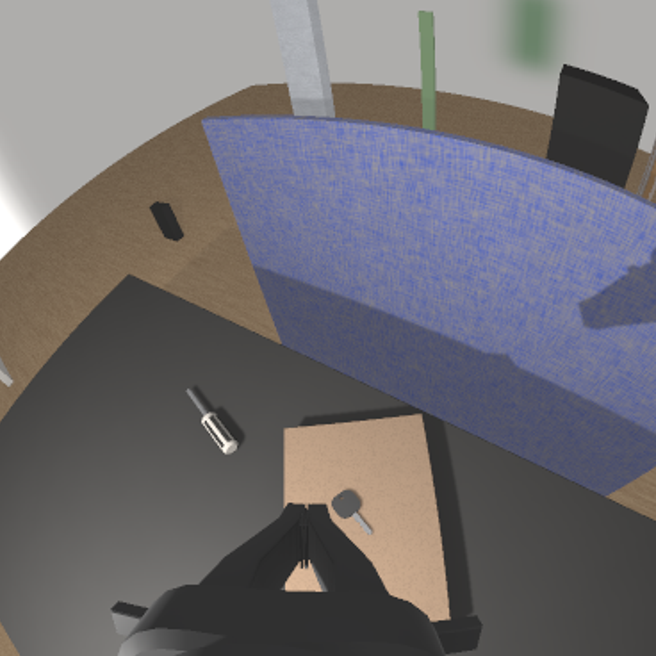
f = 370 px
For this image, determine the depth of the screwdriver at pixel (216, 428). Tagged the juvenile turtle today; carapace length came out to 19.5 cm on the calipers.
45.3 cm

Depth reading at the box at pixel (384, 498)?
36.2 cm

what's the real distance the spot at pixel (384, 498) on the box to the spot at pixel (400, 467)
3.9 cm

